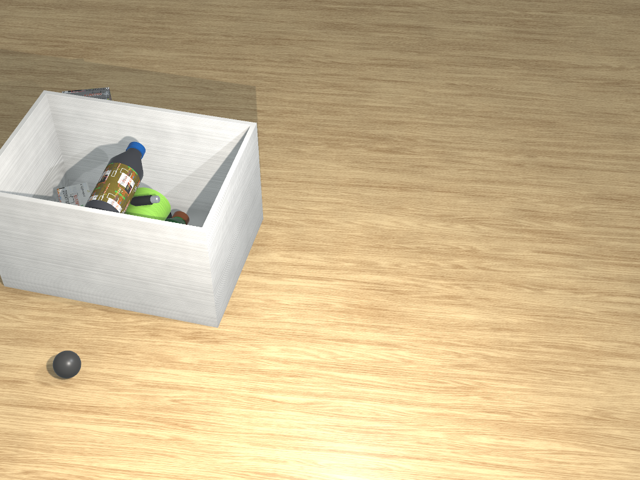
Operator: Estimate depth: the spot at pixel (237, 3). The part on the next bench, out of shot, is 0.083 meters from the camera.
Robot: 2.25 meters
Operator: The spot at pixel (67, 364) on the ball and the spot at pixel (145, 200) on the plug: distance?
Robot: 0.29 meters
